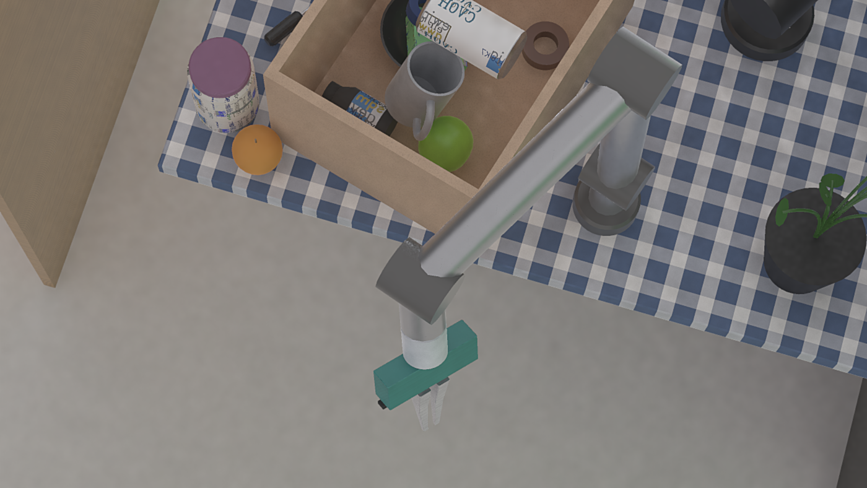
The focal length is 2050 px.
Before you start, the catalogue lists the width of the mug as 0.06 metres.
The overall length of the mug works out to 0.09 metres.
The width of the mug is 0.06 metres.
